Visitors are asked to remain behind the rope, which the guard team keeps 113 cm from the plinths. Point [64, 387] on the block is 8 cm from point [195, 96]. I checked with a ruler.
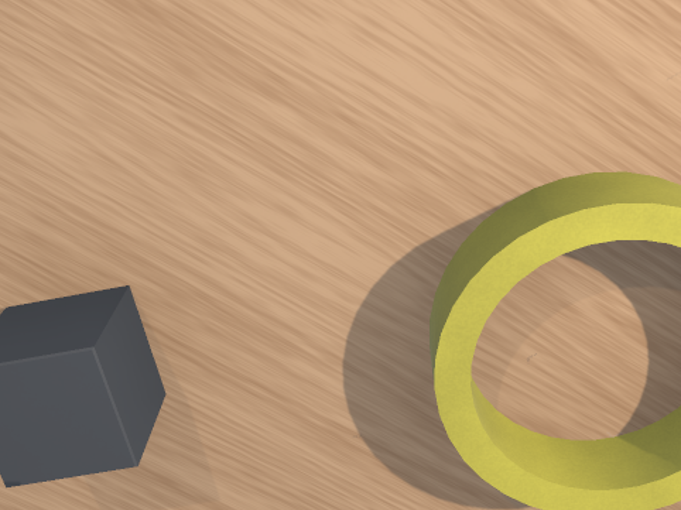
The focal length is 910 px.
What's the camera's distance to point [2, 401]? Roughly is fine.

approximately 23 cm

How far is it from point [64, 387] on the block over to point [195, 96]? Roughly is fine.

8 cm

